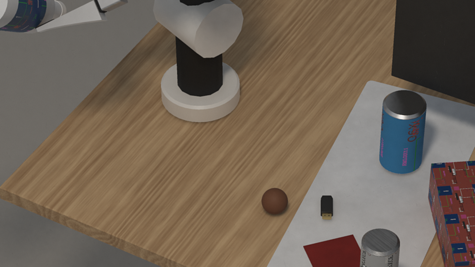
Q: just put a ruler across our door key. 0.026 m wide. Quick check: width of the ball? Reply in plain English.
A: 0.04 m, roughly.
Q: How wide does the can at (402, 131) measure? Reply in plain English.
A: Around 0.06 m across.
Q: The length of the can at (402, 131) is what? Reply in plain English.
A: 0.13 m, roughly.
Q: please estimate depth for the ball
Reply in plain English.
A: Estimated at 2.54 m.
